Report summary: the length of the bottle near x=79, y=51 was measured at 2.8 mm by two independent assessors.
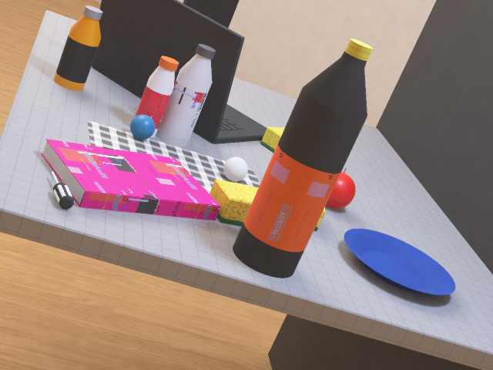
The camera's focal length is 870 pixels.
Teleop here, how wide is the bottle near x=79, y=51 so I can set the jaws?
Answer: 52 mm
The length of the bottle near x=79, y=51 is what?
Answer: About 143 mm, going by the photo. Is 2.8 mm a typo?
